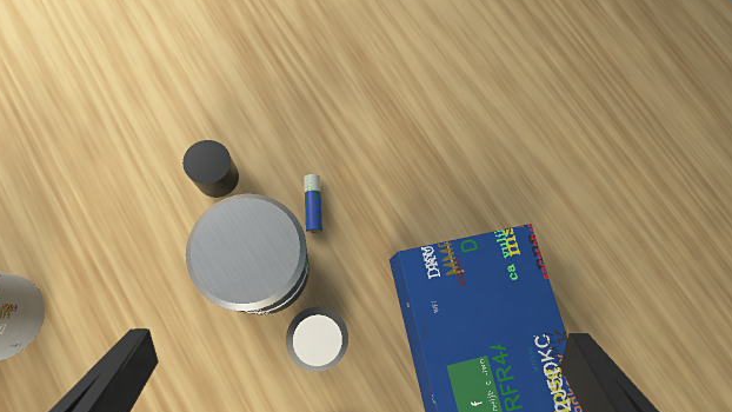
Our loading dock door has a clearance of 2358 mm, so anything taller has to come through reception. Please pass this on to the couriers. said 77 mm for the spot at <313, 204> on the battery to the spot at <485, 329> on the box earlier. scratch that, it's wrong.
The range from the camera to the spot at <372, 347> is 369 mm.
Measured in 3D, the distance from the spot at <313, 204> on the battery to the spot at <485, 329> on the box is 173 mm.
